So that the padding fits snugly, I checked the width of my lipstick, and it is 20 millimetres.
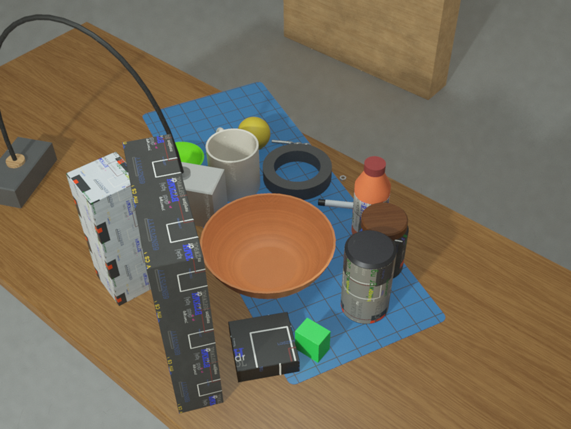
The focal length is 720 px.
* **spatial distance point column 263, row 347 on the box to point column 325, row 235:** 198 millimetres
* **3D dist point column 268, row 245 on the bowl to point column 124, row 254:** 224 millimetres
